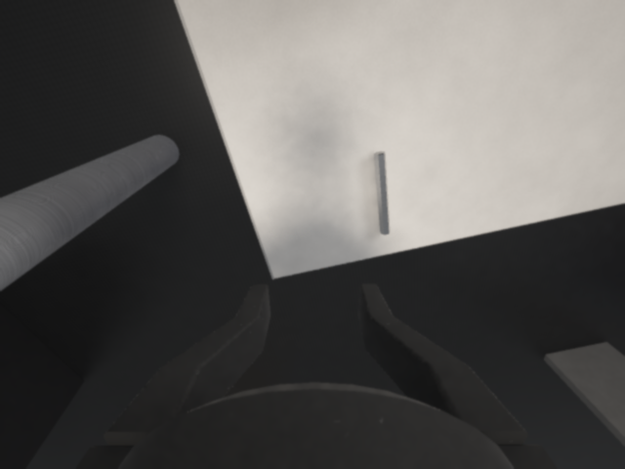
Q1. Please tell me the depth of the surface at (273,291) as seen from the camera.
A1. 1100 millimeters

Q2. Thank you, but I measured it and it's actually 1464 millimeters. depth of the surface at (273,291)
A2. 1464 millimeters

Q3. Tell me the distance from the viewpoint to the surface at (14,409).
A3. 1303 millimeters

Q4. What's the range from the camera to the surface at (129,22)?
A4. 866 millimeters

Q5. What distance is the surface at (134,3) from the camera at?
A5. 844 millimeters

